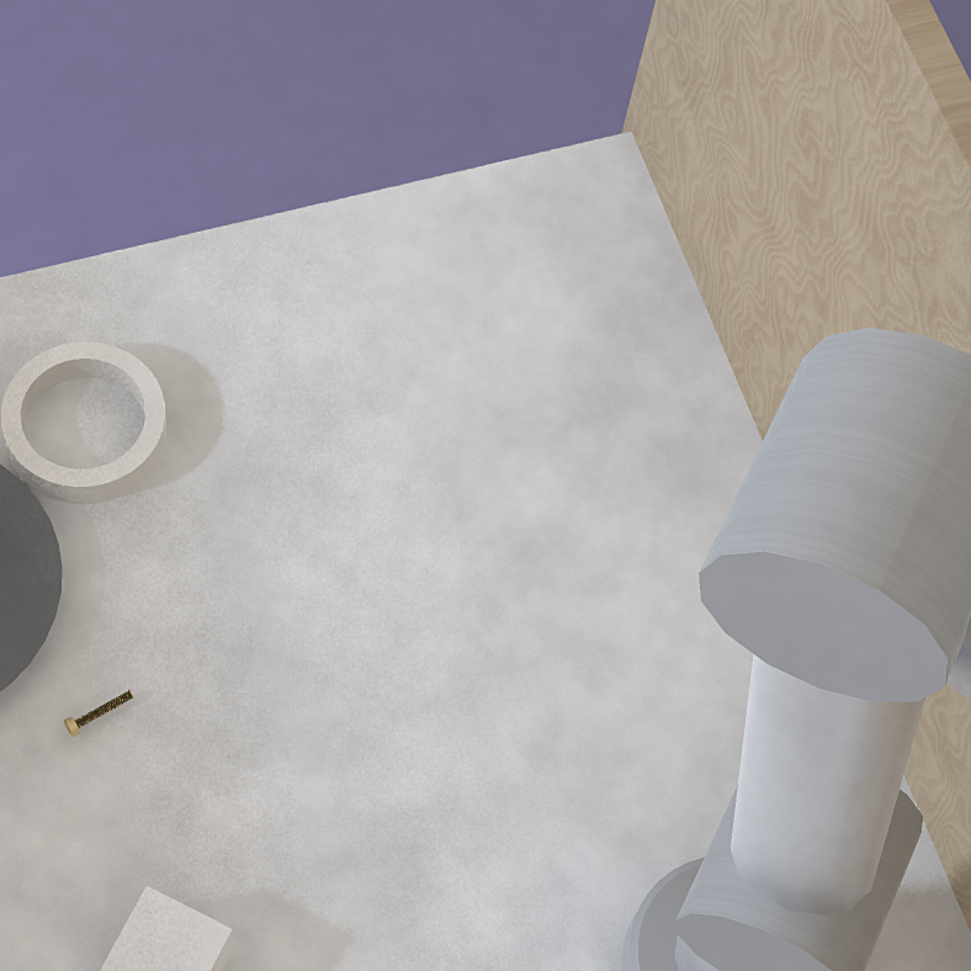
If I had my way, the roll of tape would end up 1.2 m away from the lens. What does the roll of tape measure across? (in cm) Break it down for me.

Depth ≈ 134.3 cm
Edges: (1, 422), (165, 422)
Size in pixels = 165 - 1 = 164 px
Focal length ≈ 2220 px
Physical size = depth × size in pixels / focal length = 134.3 × 164 / 2220 = 9.9 cm
